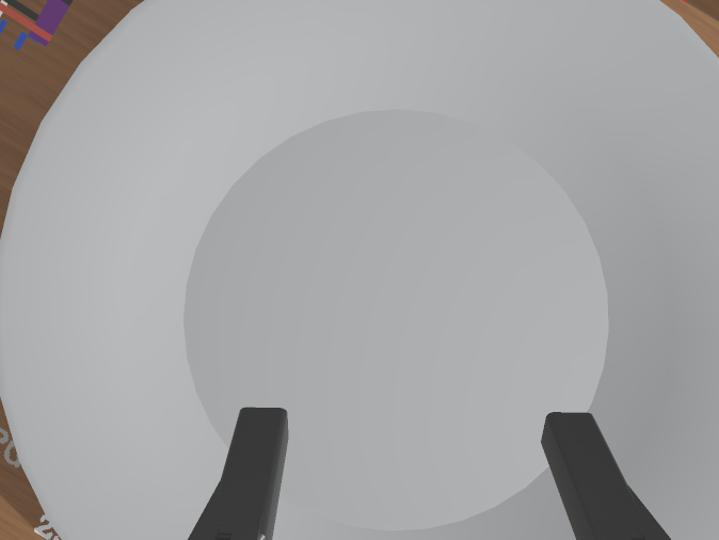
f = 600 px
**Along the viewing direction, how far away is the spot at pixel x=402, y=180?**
20.1 centimetres

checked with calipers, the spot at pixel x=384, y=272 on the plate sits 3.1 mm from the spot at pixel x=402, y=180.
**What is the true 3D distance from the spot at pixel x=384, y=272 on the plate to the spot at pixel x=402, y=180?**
It looks closer to 3.1 centimetres, so I'd double-check that 3.1 mm.

